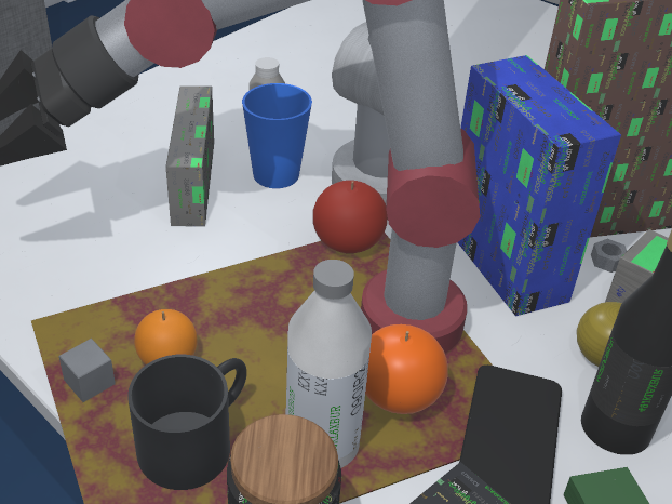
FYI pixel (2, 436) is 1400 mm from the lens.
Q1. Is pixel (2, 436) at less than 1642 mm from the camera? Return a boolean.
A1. true

